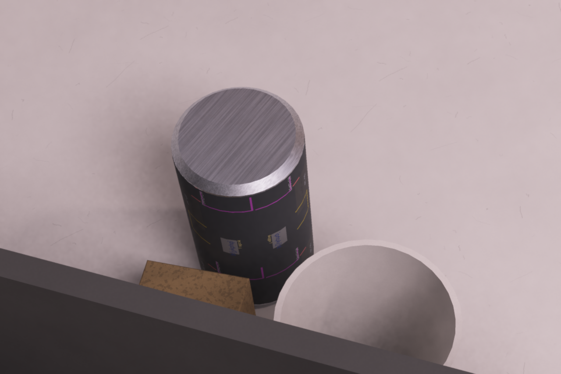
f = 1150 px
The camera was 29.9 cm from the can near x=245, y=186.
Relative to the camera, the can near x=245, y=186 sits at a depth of 29.9 cm.
